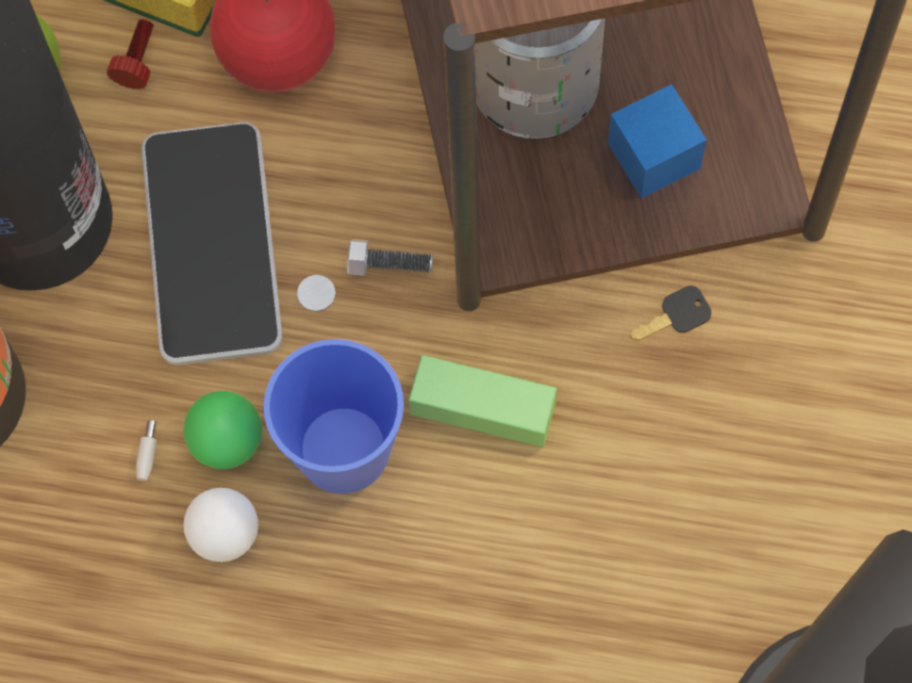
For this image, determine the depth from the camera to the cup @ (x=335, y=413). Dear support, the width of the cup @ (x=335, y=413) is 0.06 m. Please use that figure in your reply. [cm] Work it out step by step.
Actual size = 6.0 cm (from the question)
Edge pixels: (286, 358), (388, 460)
Apparent size = sqrt((388 - 286)^2 + (460 - 358)^2) = 144 px
Focal length ≈ 2270 px
Depth = focal length * actual size / apparent size = 2270 * 6.0 / 144 = 94.6 cm
